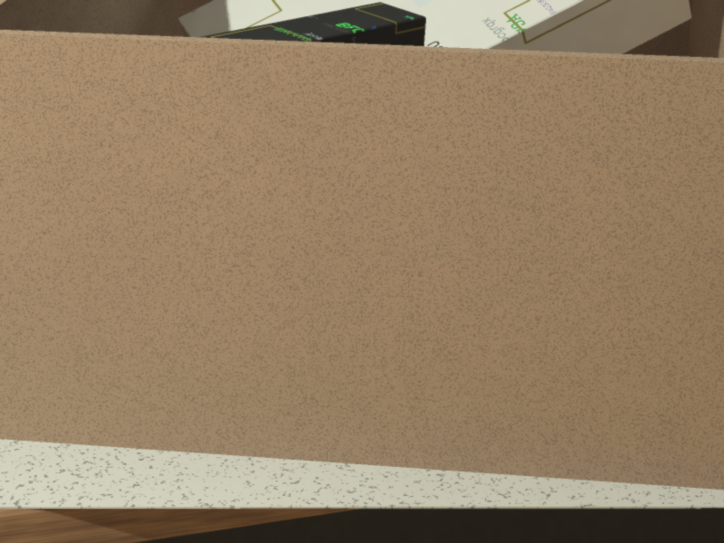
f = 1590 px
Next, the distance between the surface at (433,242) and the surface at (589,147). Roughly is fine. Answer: Approximately 9 centimetres
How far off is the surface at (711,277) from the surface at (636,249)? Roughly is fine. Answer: Approximately 4 centimetres
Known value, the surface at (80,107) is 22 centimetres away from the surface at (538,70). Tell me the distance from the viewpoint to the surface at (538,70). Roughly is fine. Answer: Approximately 73 centimetres
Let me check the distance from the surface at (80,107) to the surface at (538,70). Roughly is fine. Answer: 22 centimetres
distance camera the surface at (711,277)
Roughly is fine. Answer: Approximately 76 centimetres
